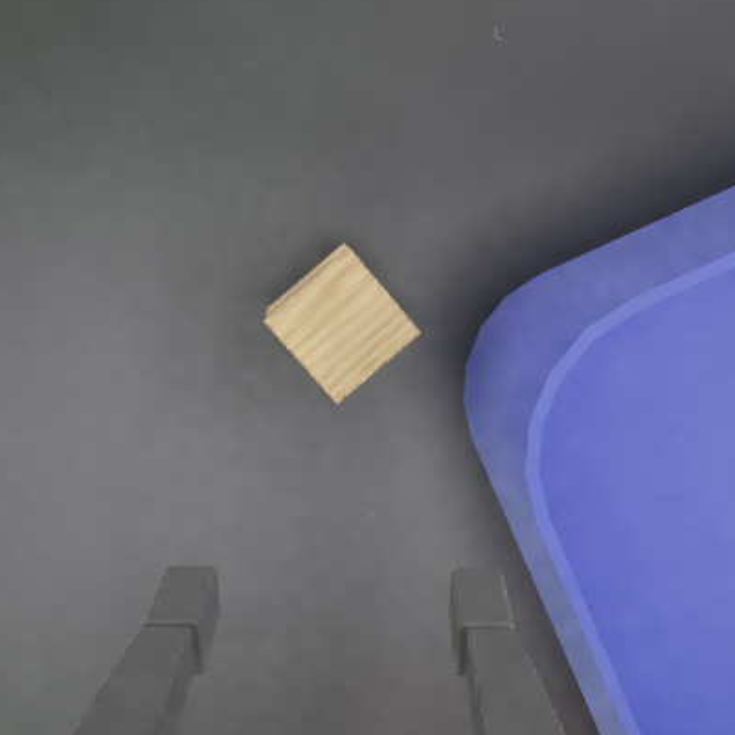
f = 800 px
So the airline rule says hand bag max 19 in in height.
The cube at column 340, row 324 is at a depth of 10.3 in.
